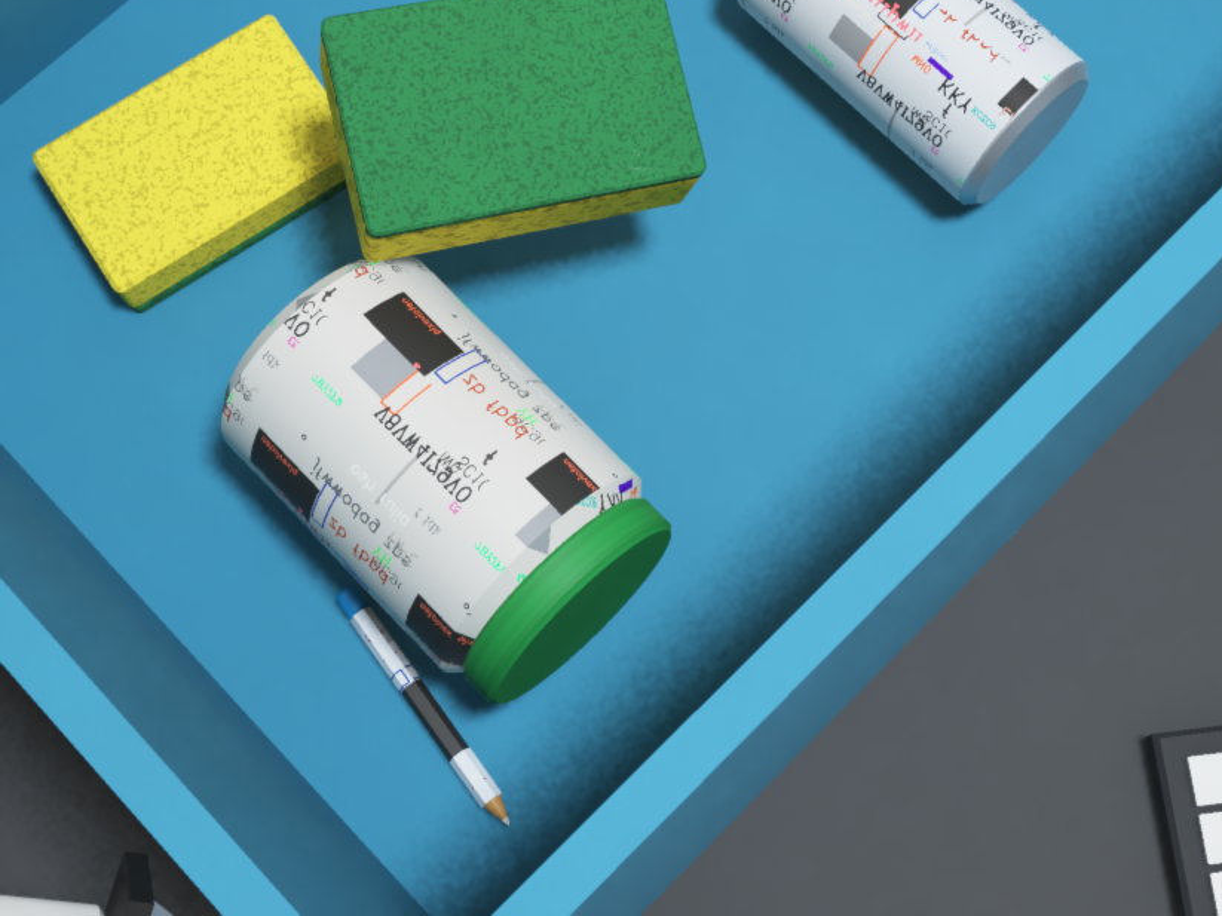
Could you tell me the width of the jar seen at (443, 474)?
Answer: Approximately 8.7 cm
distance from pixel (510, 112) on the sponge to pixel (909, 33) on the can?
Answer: Approximately 15 cm
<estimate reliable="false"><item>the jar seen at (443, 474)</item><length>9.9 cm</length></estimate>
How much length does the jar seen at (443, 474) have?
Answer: Approximately 15 cm
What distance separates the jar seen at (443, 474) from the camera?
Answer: Approximately 58 cm
